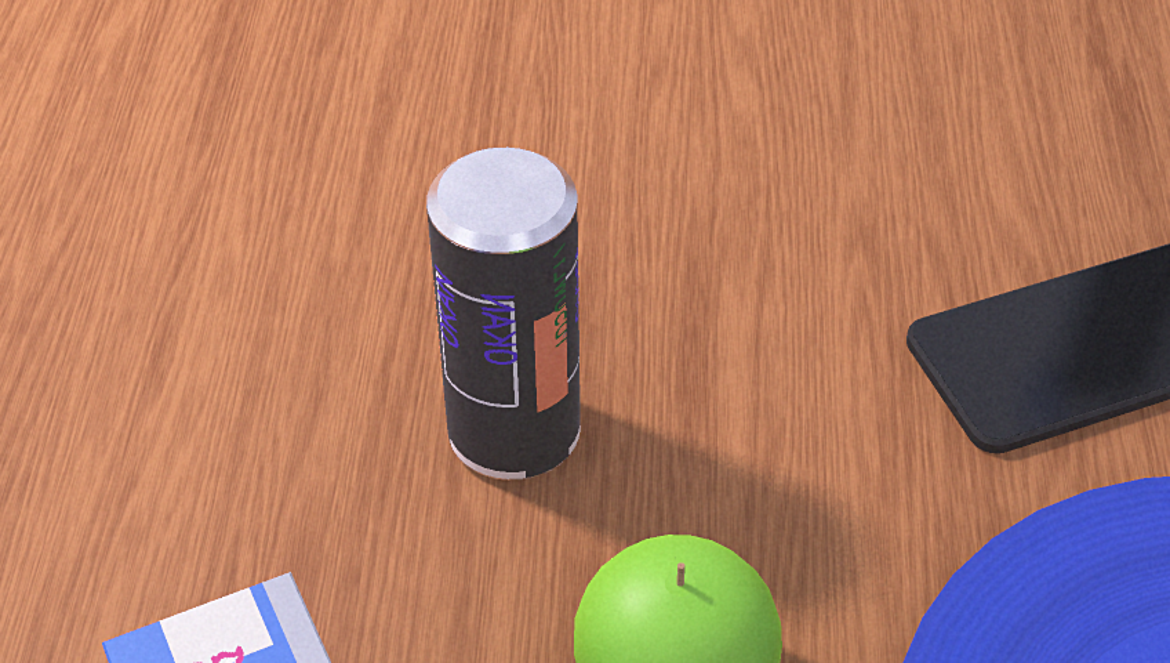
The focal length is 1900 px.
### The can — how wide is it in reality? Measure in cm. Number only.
5.1

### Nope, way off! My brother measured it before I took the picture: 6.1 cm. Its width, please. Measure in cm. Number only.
6.1

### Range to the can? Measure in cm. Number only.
80

